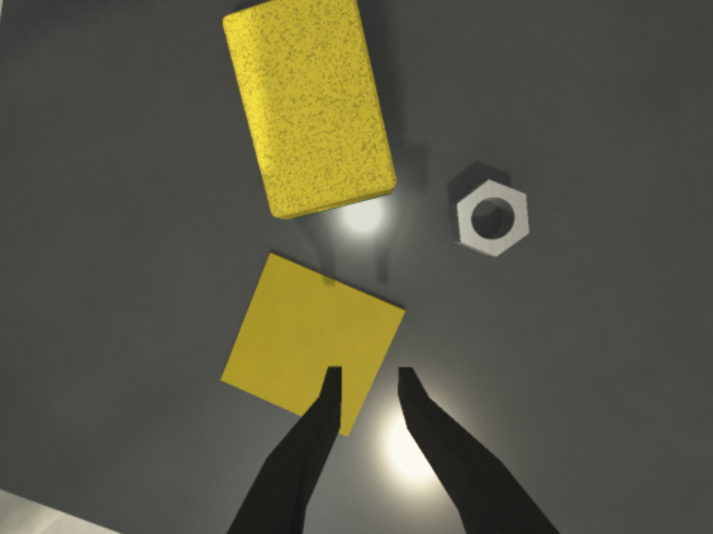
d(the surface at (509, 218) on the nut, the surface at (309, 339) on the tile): 14.7 centimeters
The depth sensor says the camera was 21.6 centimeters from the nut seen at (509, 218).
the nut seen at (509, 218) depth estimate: 21.6 centimeters
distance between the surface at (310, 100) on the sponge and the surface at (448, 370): 18.7 centimeters
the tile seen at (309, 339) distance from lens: 23.7 centimeters
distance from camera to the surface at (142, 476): 25.6 centimeters
